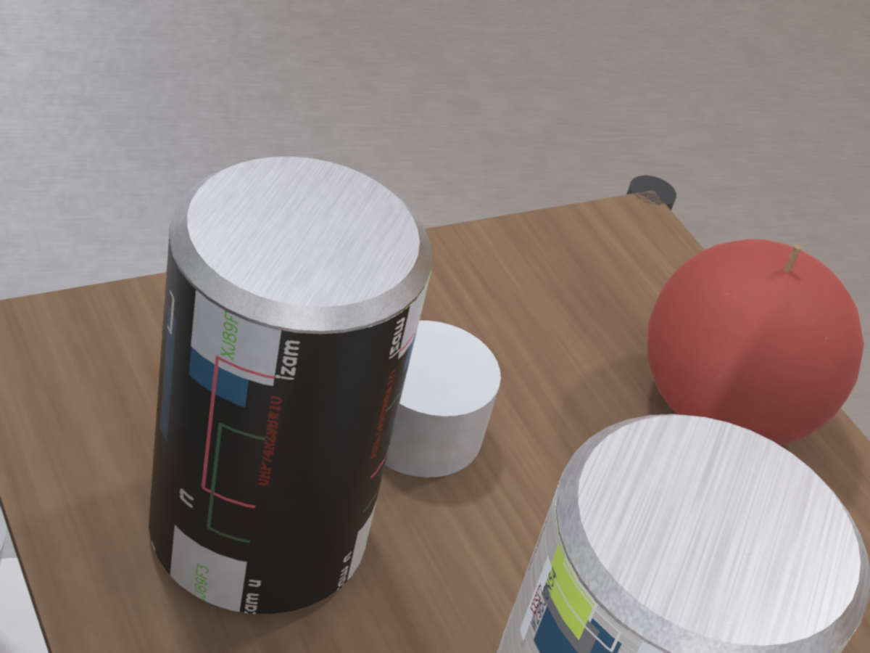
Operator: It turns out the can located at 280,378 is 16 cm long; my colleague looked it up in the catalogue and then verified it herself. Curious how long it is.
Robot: 16 cm
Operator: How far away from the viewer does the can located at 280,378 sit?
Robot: 41.3 cm
